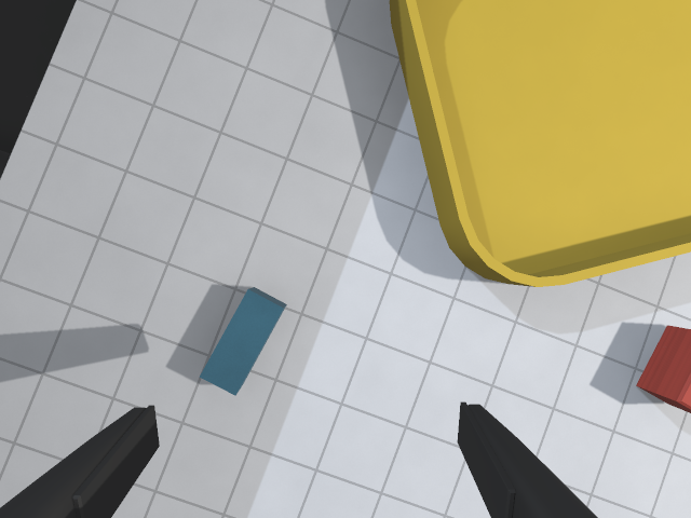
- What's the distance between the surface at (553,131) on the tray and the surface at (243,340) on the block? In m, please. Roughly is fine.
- 0.23 m
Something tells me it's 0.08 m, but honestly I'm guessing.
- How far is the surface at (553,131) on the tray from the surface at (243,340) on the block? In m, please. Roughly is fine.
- 0.23 m
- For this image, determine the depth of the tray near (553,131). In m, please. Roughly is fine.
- 0.24 m
